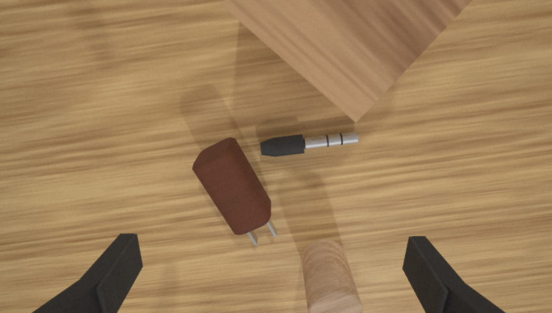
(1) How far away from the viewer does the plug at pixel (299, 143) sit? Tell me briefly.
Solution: Roughly 16.6 centimetres.
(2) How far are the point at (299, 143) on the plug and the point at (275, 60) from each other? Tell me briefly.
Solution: ~4.4 centimetres
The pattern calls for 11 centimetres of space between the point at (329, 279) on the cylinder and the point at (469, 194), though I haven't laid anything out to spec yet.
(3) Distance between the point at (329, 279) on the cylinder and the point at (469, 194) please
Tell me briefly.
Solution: I'd say 10.1 centimetres.
